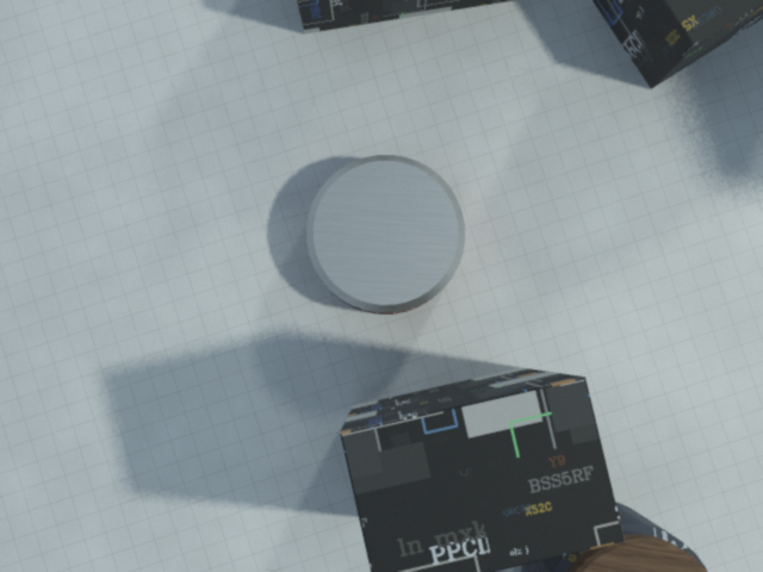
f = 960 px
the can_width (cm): 8.3
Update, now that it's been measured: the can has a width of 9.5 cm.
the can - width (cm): 9.5
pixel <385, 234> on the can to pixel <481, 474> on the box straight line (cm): 20.1
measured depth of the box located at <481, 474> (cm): 41.7
